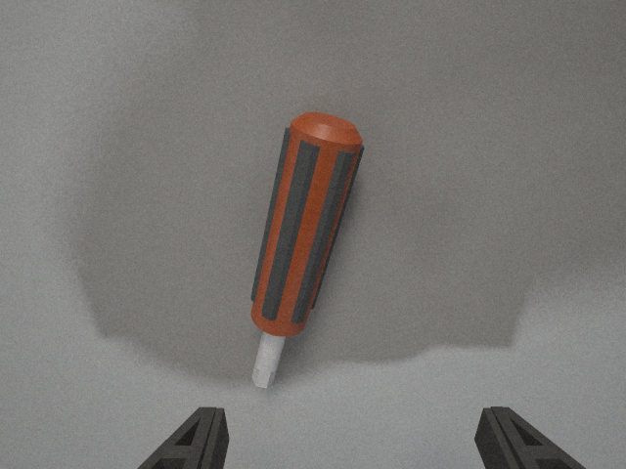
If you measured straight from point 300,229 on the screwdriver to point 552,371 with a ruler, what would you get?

Around 132mm.

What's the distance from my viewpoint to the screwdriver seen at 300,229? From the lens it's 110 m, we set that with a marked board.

It looks closer to 109mm, so I'd double-check that 110 m.

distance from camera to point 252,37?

About 105mm from the camera.

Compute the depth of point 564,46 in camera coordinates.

About 103mm.

